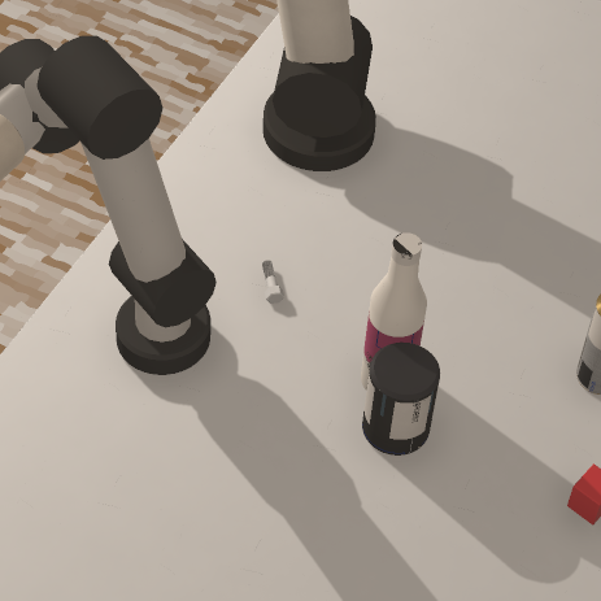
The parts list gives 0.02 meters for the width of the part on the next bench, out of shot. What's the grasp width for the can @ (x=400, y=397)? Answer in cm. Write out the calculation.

Depth: about 165.2 cm
Endpoints: (367, 393), (433, 404)
Span in pixels = sqrt((433 - 367)^2 + (404 - 393)^2) = 67 px
Focal length: about 1590 px
Physical span = depth * span in pixels / focal length = 165.2 * 67 / 1590 = 7.0 cm
